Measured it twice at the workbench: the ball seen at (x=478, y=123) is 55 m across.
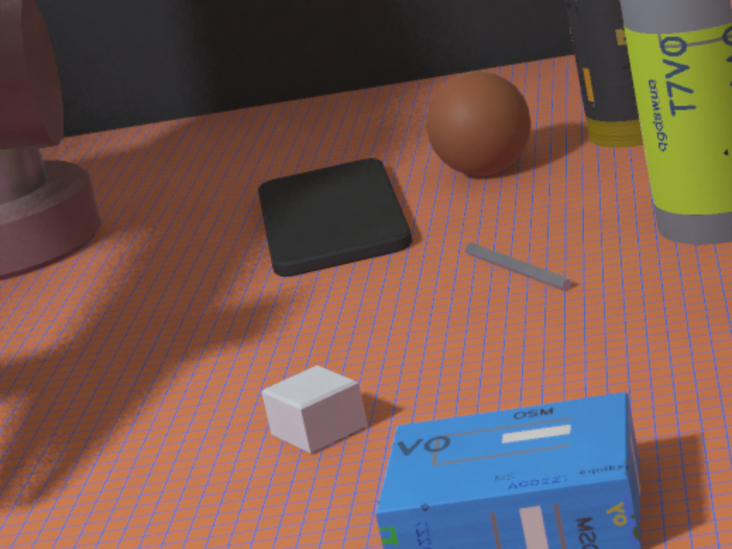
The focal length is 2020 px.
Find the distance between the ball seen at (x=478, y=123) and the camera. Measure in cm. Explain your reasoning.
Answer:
55 m can't be right, so I'll go by the picture.
Actual size: about 5.5 cm
Edges: (428, 124), (531, 124)
Apparent size = 531 - 428 = 103 px
Depth = focal length * actual size / apparent size = 2020 * 5.5 / 103 = 107.9 cm
